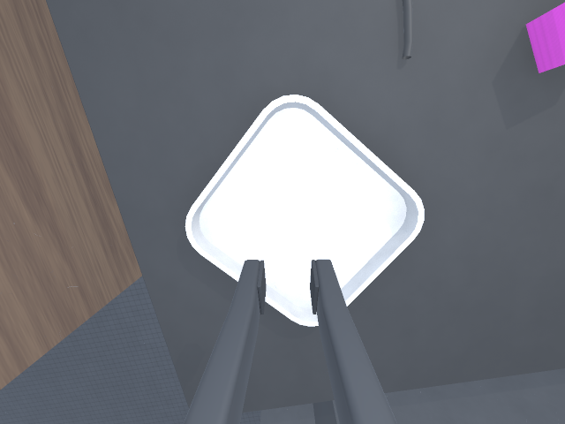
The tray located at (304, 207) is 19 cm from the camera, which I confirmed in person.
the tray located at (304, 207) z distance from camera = 19 cm.
